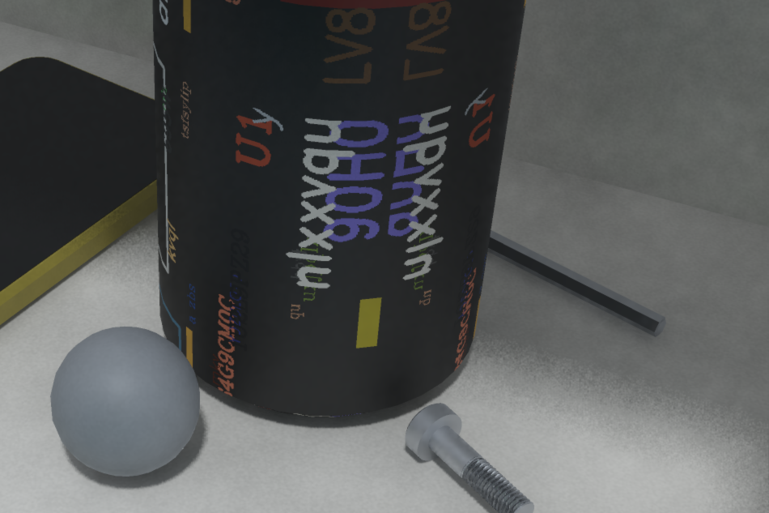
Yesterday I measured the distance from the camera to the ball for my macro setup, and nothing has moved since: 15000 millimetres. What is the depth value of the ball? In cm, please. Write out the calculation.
15000 millimetres can't be right, so I'll go by the picture.
True size: about 2.8 cm
Edge pixels: (51, 401), (199, 401)
Apparent size = 199 - 51 = 148 px
Focal length: about 1480 px
Depth = focal length * true size / apparent size = 1480 * 2.8 / 148 = 28.0 cm
